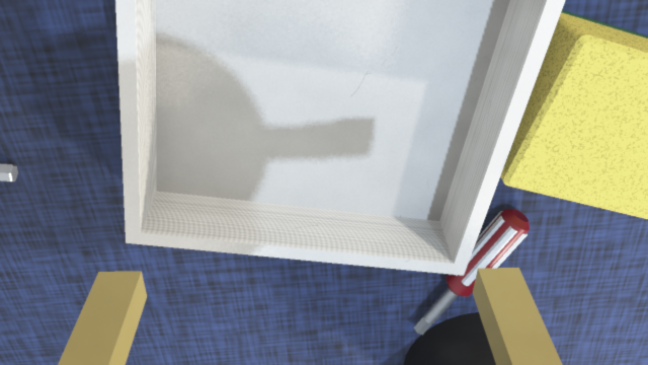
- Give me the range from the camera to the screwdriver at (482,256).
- 292 millimetres.
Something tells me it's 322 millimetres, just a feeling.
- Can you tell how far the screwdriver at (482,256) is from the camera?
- 292 millimetres or so.
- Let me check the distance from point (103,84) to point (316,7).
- 99 millimetres
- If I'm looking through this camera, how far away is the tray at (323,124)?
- Looks like 261 millimetres.
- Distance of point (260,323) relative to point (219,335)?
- I'd say 26 millimetres.
